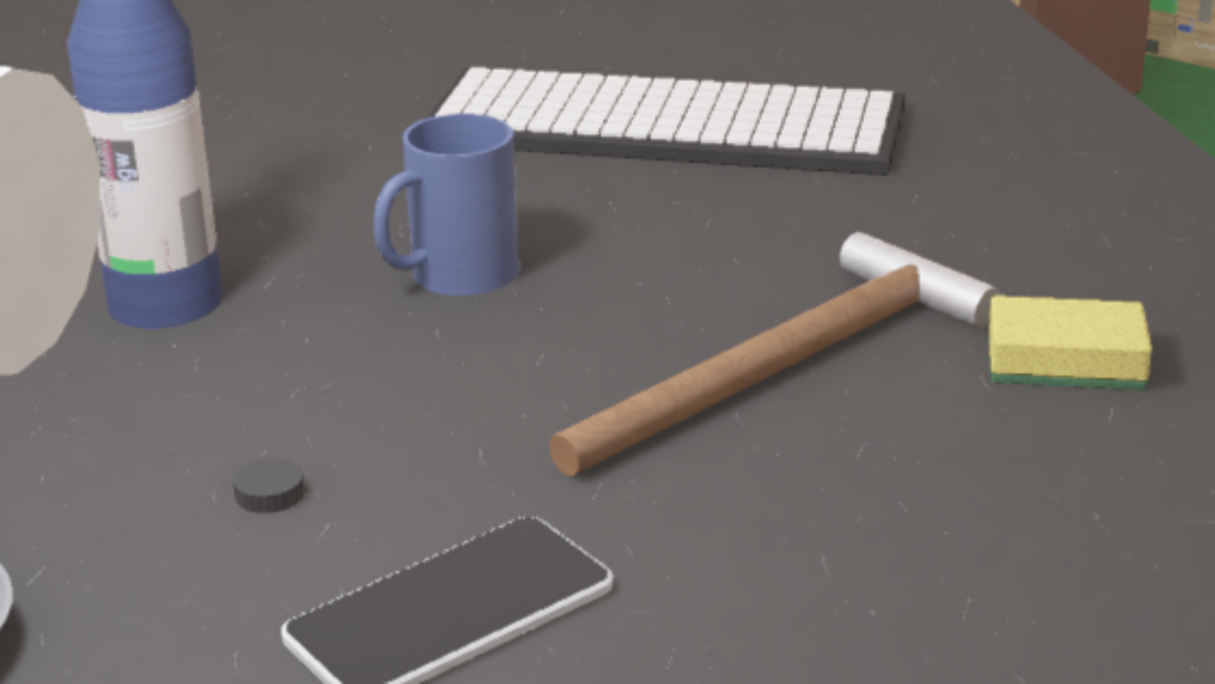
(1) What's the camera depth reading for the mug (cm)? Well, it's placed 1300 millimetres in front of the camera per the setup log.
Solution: 130 centimeters
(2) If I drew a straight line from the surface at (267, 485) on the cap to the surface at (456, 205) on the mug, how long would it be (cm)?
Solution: Approximately 26.3 centimeters
